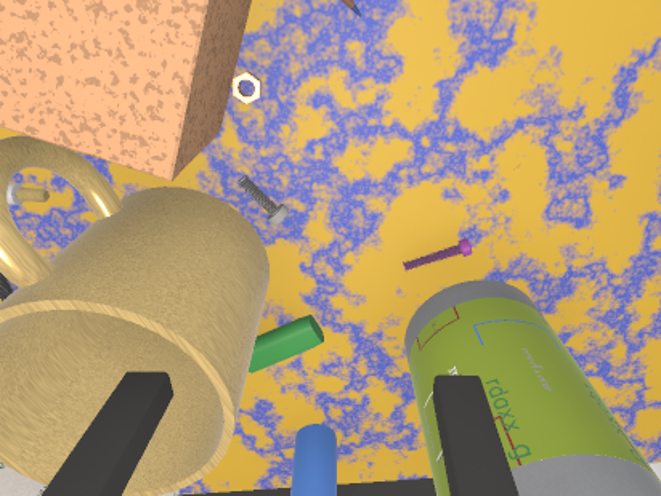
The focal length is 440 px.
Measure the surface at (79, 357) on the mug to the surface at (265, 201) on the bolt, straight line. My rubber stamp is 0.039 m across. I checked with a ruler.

0.096 m

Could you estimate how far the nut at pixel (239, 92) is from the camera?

0.166 m

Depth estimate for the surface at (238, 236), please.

0.179 m

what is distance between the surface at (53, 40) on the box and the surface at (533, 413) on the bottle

0.168 m

